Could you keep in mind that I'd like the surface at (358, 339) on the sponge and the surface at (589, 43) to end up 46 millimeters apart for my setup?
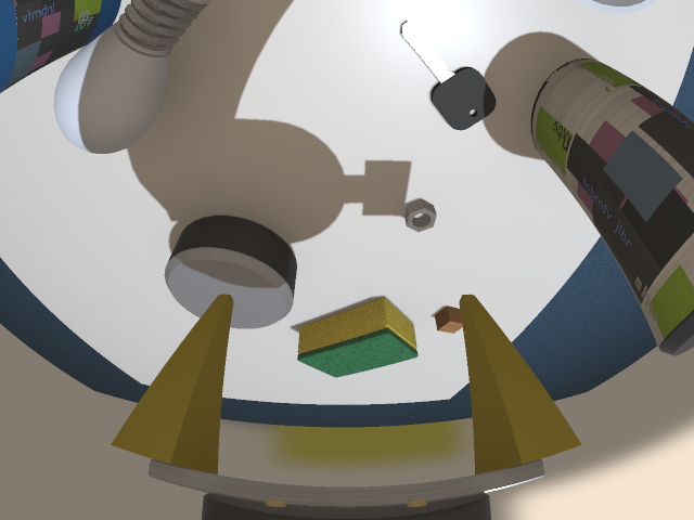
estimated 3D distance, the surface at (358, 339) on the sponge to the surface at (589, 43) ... 241 millimeters
